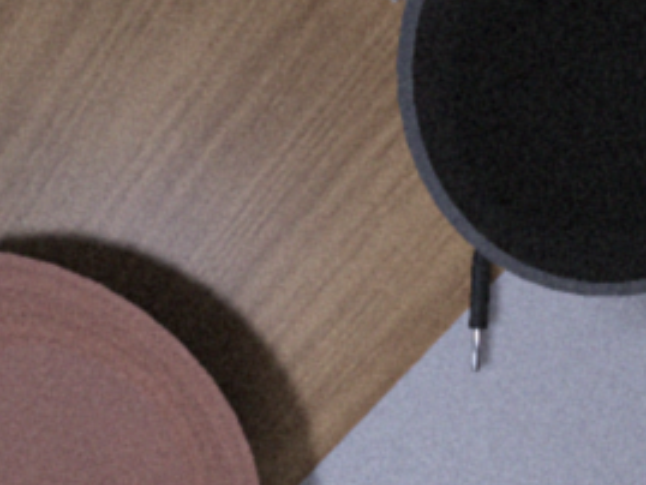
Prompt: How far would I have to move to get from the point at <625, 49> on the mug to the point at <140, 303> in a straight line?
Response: 20.6 cm

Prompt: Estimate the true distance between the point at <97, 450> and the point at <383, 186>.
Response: roughly 16.7 cm

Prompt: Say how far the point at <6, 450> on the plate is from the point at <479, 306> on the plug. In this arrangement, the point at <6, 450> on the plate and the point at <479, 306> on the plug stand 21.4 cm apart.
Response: That's given as 21.4 cm.

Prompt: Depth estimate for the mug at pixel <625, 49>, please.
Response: The depth is 19.8 cm.

